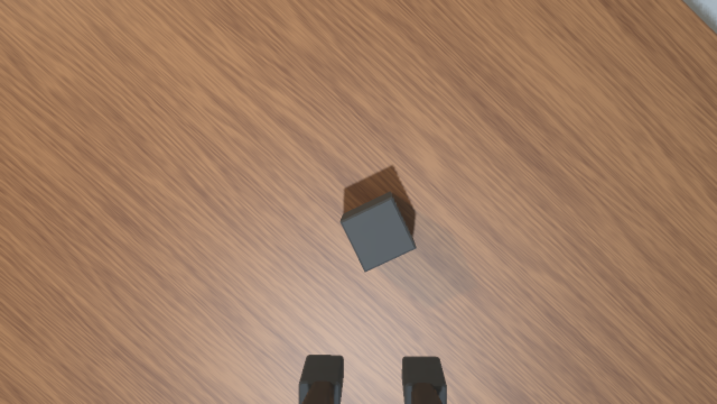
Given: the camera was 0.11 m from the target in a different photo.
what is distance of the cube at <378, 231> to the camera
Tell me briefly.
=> 0.41 m from the camera.
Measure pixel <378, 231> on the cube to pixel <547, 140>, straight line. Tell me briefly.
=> I'd say 0.15 m.
